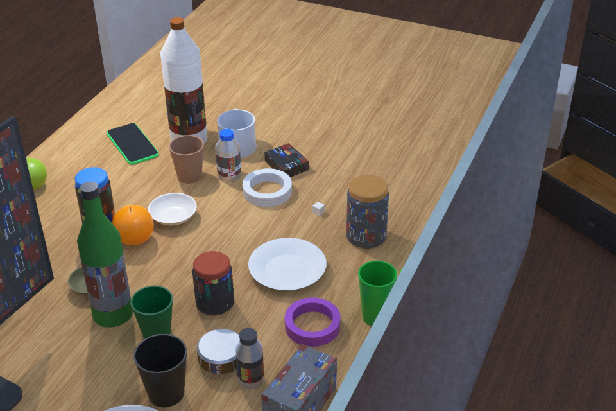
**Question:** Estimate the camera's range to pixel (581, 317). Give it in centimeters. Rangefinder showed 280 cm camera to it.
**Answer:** 280 cm

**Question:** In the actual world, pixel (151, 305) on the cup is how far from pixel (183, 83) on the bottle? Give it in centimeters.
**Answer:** ~59 cm

